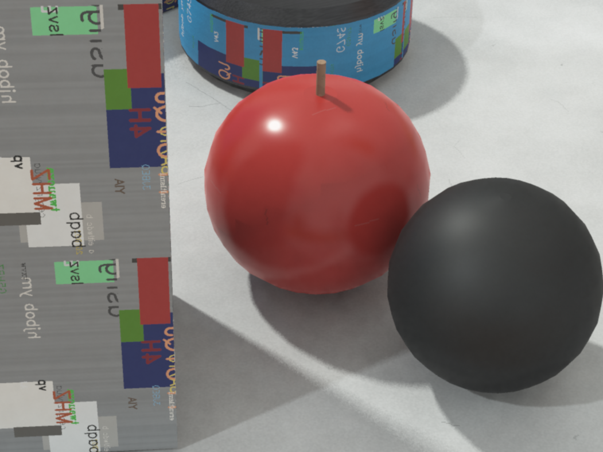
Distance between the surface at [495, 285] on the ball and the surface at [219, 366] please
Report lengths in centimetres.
About 8.5 cm
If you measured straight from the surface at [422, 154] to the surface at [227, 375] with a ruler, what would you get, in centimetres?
About 8.2 cm
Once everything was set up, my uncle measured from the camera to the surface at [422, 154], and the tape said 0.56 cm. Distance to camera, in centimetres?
It looks closer to 41.8 cm, so I'd double-check that 0.56 cm.
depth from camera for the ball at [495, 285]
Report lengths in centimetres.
About 36.6 cm
